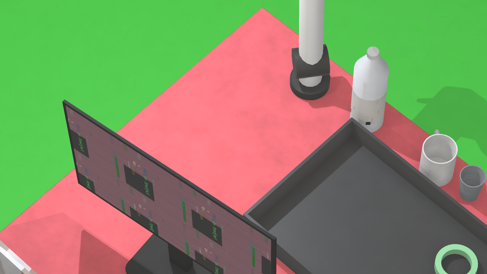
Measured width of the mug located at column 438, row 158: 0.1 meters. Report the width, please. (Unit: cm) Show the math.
Real size = 10.0 cm (given)
So the width is 10.0 cm.
